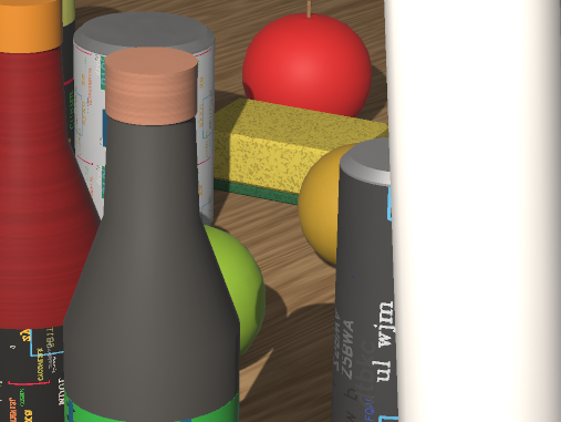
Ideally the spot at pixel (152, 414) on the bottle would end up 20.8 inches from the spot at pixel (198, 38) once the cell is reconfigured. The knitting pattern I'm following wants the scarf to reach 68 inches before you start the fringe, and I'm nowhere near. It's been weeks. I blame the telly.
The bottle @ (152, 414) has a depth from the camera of 29.3 inches.
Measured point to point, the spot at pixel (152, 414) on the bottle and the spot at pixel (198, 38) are 18 inches apart.
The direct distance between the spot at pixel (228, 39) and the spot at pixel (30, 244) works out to 29.9 inches.
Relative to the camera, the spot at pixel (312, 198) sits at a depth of 45 inches.
